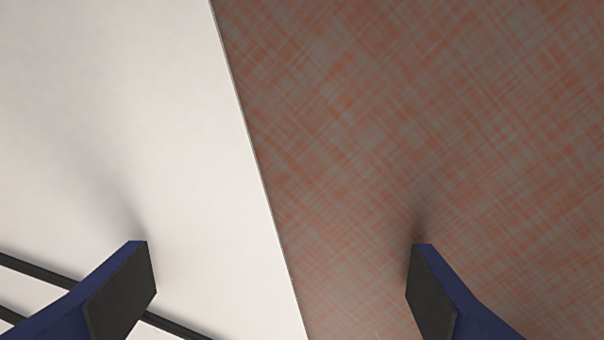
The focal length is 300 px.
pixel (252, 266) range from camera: 11 centimeters
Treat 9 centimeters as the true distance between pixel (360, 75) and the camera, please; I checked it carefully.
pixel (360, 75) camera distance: 9 centimeters
